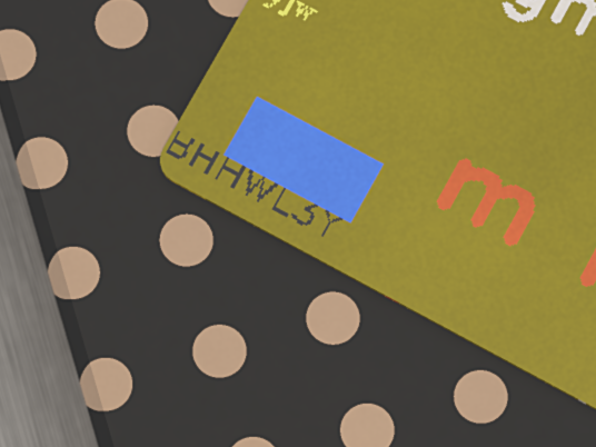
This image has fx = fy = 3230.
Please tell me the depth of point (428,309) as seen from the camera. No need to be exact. 43 centimeters
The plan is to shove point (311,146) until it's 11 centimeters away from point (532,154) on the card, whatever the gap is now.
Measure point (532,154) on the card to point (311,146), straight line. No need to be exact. 3 centimeters
